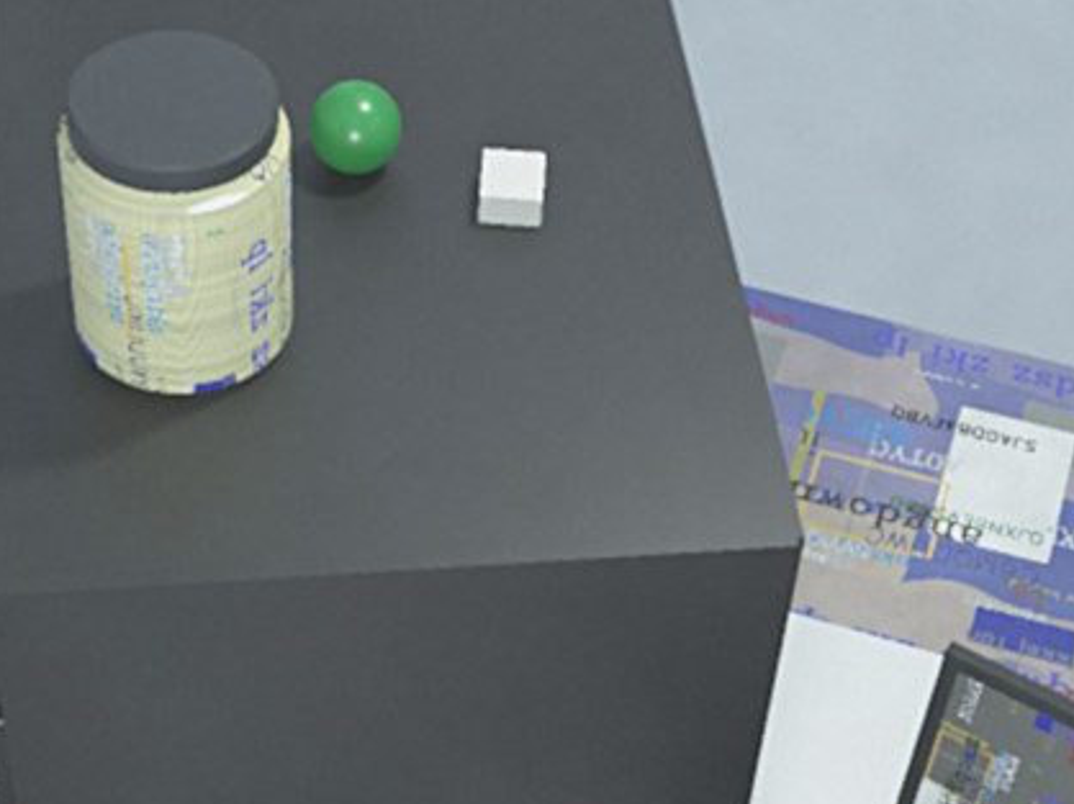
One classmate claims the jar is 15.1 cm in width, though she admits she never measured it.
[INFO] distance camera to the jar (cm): 103.3
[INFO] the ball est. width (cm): 3.7
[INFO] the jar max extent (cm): 14.3
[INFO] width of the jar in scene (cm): 8.6
